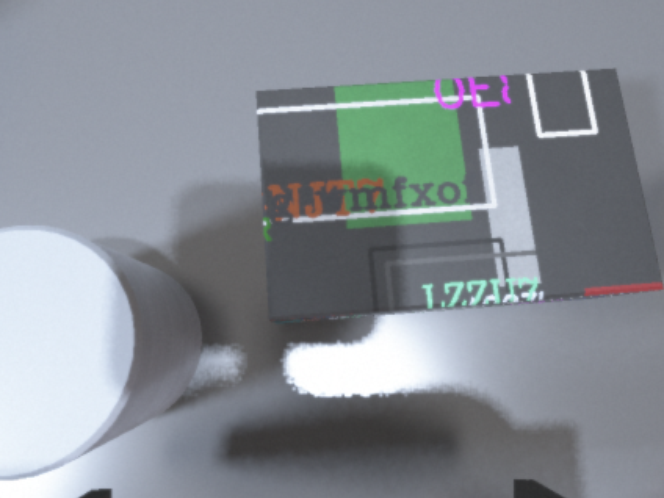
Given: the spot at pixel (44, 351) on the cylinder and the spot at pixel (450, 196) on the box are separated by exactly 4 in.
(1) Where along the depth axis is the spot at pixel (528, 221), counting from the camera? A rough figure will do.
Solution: 5 in
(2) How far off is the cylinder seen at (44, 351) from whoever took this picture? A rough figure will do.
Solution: 4 in
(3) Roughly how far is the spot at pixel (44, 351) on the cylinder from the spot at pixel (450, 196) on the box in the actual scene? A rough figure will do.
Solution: 4 in
